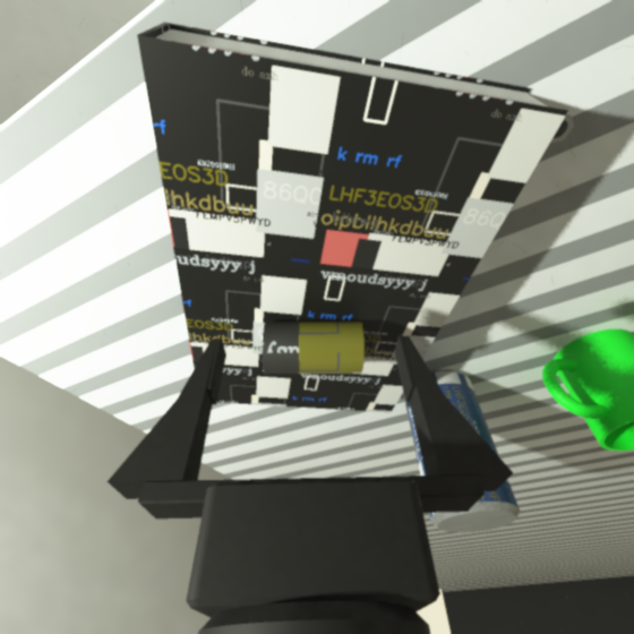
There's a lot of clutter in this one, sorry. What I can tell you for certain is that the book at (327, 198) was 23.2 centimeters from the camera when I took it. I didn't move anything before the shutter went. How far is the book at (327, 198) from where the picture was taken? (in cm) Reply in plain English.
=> The book at (327, 198) is at a depth of 23.2 cm.
